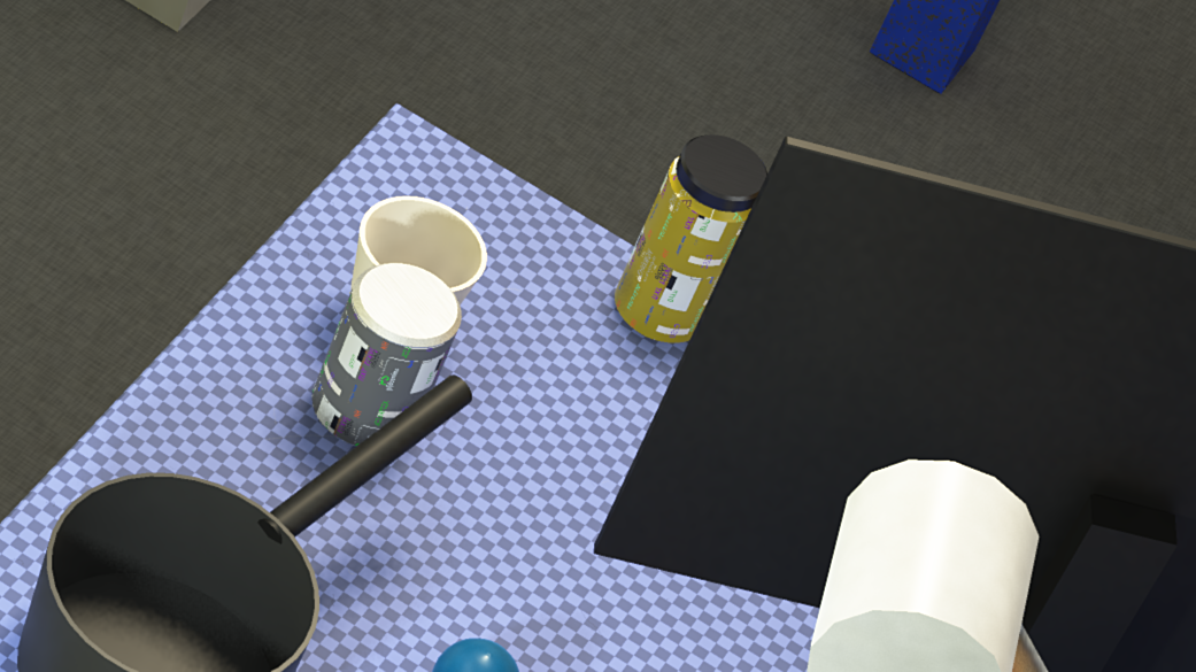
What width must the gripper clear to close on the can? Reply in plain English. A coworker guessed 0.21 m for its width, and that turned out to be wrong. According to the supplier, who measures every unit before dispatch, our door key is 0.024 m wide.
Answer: The true width of the can is 0.07 m.
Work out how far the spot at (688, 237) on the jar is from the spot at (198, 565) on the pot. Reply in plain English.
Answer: From the spot at (688, 237) on the jar to the spot at (198, 565) on the pot it is 0.44 m.
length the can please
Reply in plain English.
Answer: The longest visible dimension of the can is 0.13 m.
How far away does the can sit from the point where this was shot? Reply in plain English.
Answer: Seen from the camera, the can lies at a depth of 2.94 m.
